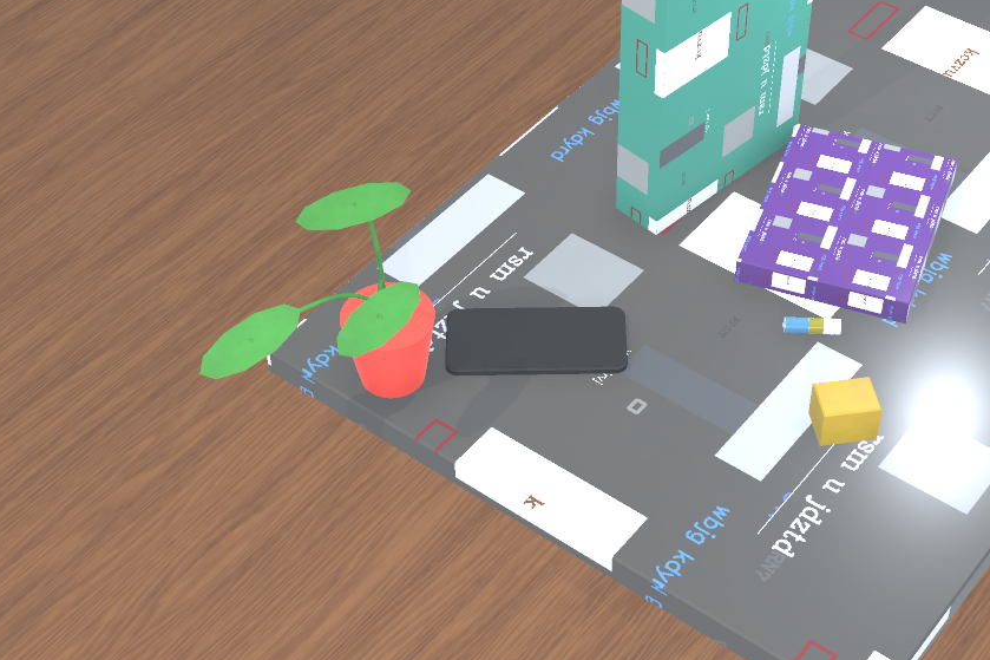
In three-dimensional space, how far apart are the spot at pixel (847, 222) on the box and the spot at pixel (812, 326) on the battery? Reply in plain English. Around 0.13 m, point to point.
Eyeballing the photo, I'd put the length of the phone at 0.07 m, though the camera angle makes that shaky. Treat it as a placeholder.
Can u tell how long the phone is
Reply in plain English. 0.16 m, roughly.
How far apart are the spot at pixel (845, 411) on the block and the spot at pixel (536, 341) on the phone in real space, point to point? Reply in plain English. The distance is about 0.28 m.
